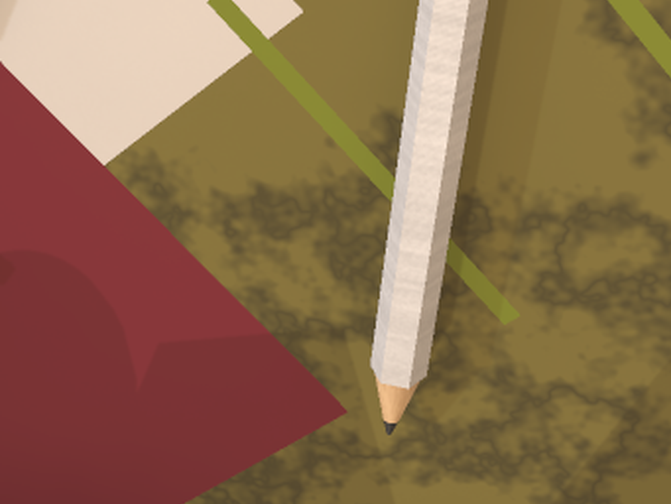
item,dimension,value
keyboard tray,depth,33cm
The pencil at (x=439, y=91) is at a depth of 23.2cm.
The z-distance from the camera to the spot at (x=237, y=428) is 29.4cm.
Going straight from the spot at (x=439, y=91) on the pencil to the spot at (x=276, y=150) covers 3.6cm.
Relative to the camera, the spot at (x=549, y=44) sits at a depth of 23.5cm.
